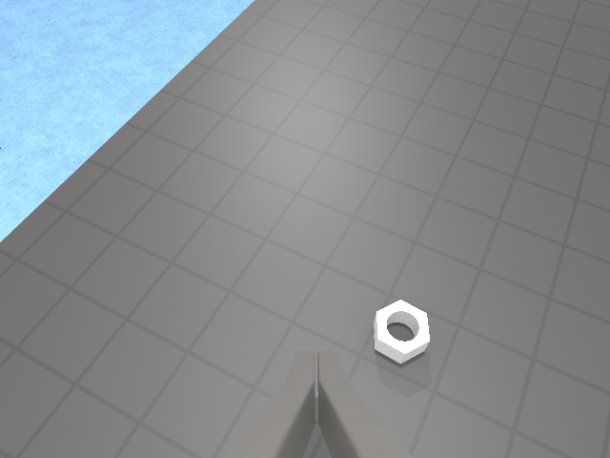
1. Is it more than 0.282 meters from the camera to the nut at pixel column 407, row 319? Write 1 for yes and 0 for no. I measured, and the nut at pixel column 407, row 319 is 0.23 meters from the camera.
0
